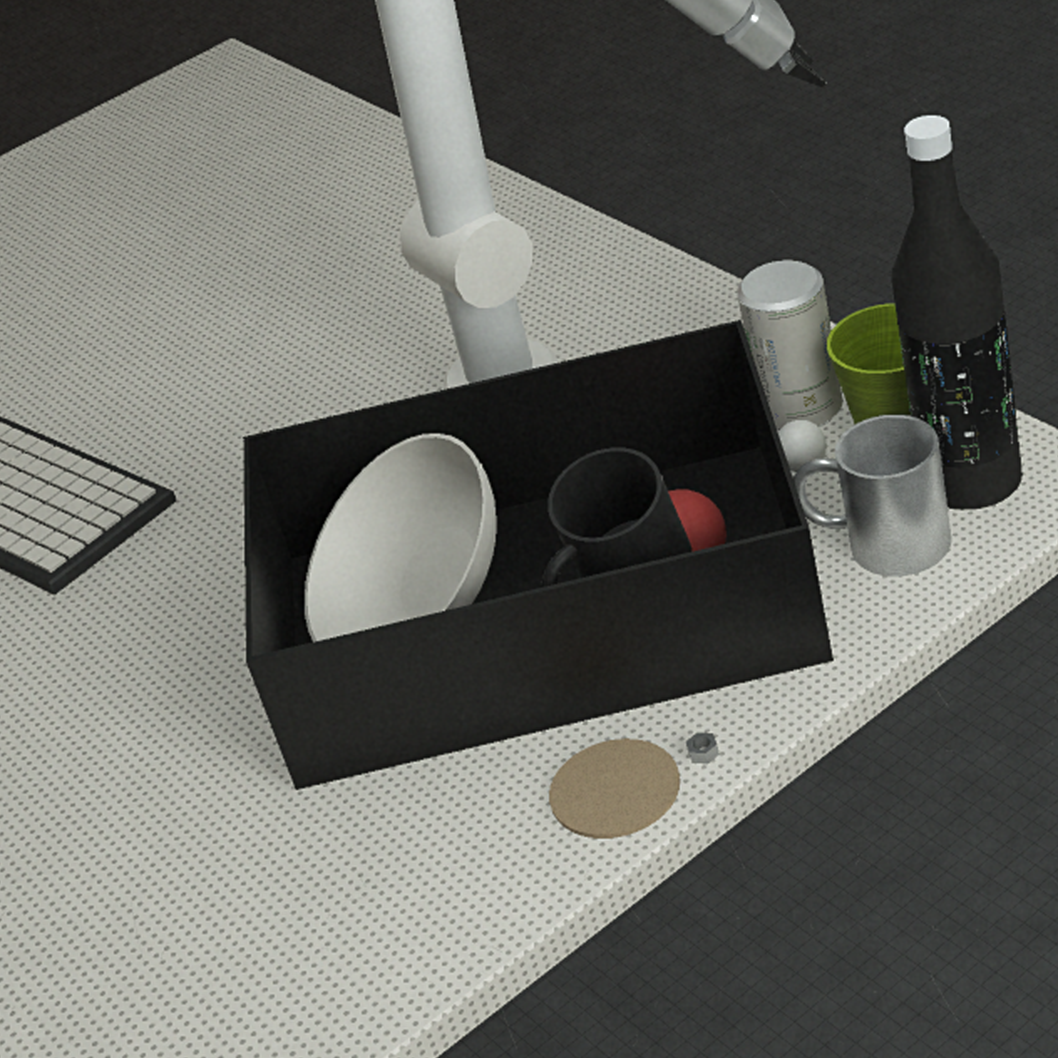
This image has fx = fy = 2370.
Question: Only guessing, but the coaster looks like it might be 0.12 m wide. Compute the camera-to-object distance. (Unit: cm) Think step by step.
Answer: Actual size ≈ 8.7 cm
Edges: (551, 809), (677, 767)
Size in pixels = sqrt((677 - 551)^2 + (809 - 767)^2) = 133 px
Distance from the camera = focal length * actual size / size in pixels = 2370 * 8.7 / 133 = 155.0 cm
